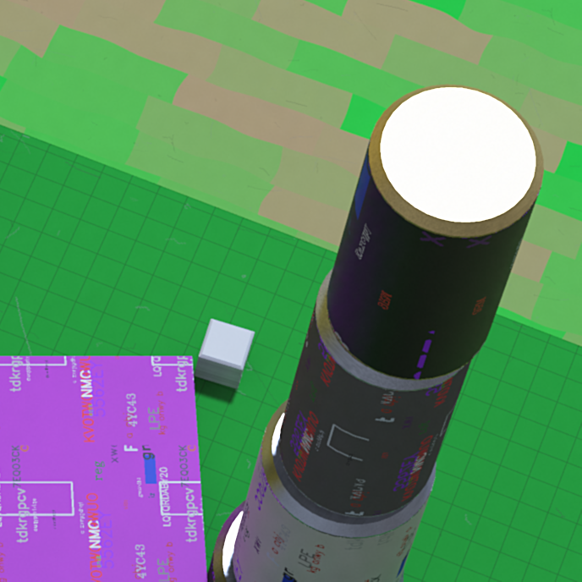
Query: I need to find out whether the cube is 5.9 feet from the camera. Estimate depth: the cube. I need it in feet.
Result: Relative to the camera, the cube sits at a depth of 6.7 feet.
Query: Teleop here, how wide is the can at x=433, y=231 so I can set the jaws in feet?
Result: Measured across, the can at x=433, y=231 comes to 0.2 feet.
